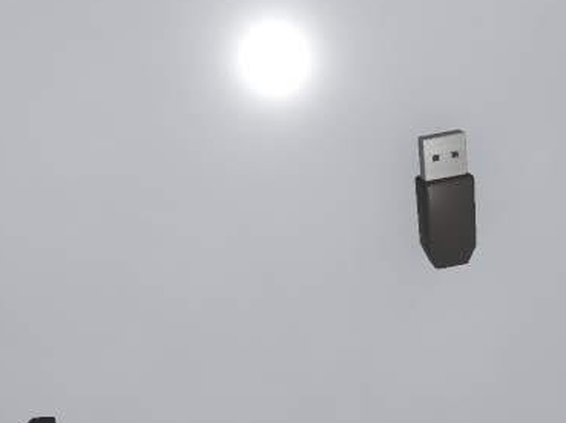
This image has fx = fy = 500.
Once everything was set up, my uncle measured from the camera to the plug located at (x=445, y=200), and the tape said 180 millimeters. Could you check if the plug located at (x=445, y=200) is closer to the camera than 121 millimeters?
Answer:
no
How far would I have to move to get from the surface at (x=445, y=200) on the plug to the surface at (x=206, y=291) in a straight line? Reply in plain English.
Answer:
99 millimeters
